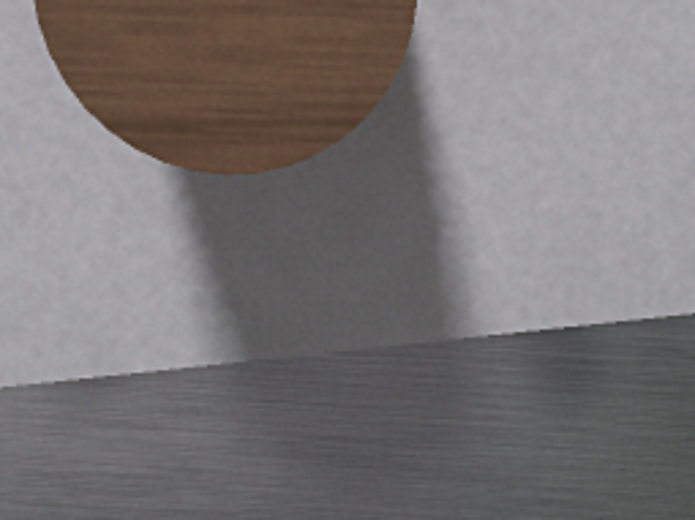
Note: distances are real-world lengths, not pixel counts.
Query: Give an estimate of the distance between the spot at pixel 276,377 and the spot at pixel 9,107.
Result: My estimate is 4.4 cm.
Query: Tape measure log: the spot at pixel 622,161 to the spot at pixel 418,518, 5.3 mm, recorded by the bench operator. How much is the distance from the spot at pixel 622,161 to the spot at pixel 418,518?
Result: I think there's been a mix-up: it looks like 5.3 cm, not 5.3 mm.
